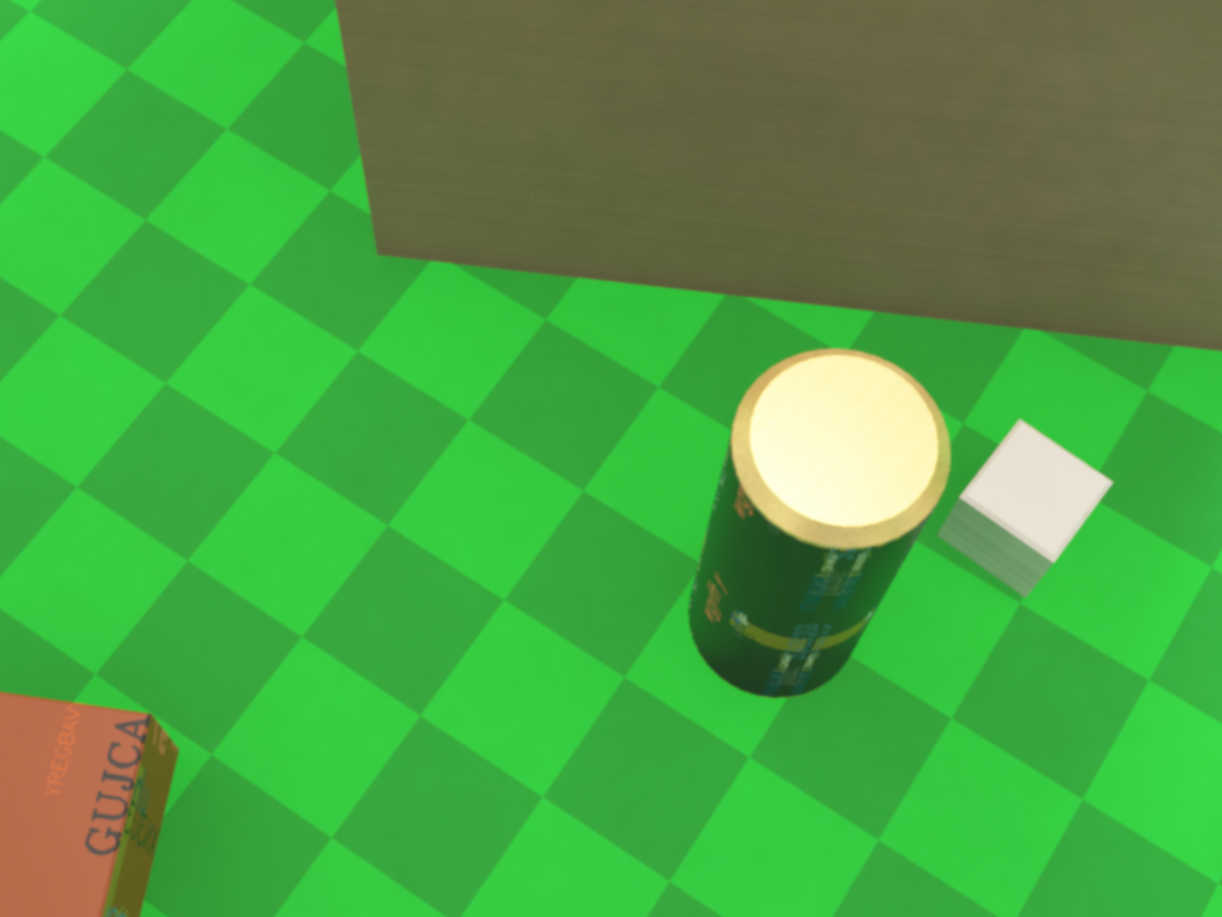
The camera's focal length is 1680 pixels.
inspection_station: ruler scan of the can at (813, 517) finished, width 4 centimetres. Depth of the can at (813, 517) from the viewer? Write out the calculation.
Actual span ~ 4.0 cm (as stated)
Opposite edges: (721, 473), (896, 572)
Apparent span = sqrt((896 - 721)**2 + (572 - 473)**2) = 201 px
Distance from the camera = focal length * actual span / apparent span = 1680 * 4.0 / 201 = 33.4 cm
